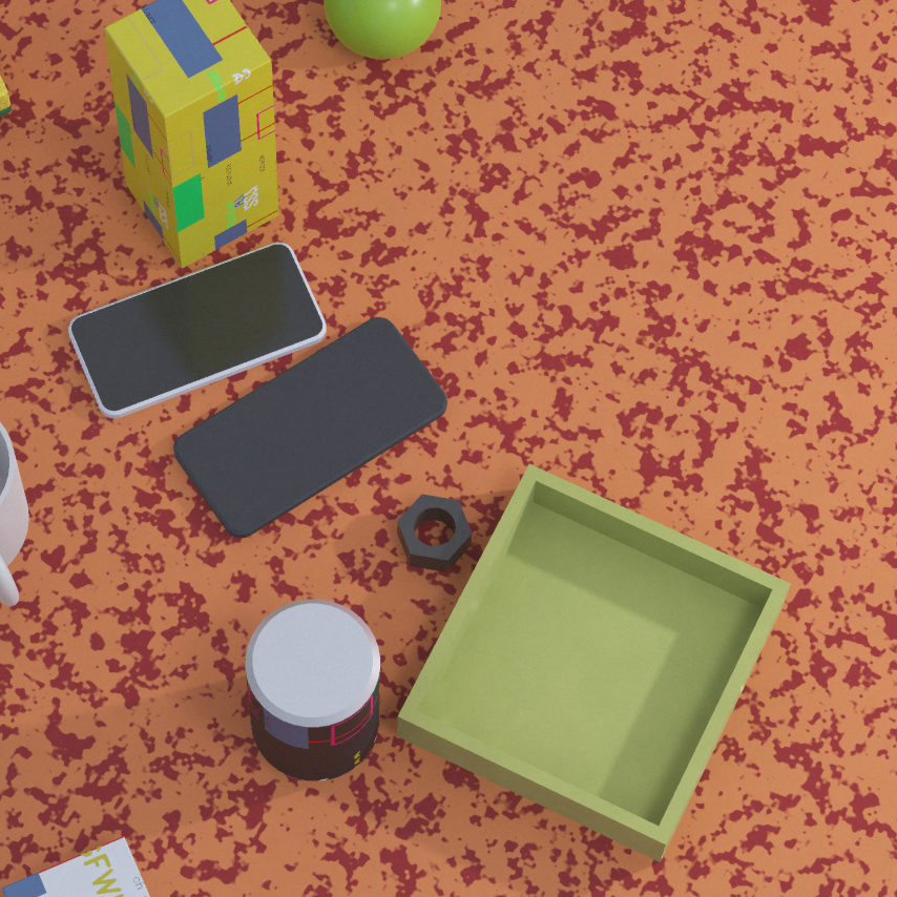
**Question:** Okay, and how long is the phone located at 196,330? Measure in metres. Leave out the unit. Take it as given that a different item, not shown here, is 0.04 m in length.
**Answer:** 0.15

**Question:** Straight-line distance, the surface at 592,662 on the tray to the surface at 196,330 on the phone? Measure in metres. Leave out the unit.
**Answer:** 0.31

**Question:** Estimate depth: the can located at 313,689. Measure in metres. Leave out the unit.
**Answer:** 1.74

